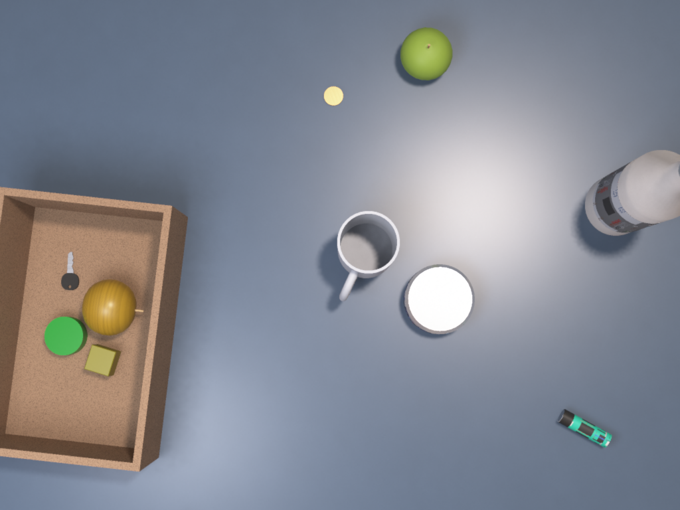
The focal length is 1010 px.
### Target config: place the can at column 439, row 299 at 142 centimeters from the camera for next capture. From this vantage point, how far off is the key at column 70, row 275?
Around 126 centimeters

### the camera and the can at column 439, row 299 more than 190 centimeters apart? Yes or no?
No

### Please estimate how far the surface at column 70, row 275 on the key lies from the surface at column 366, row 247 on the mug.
Around 37 centimeters

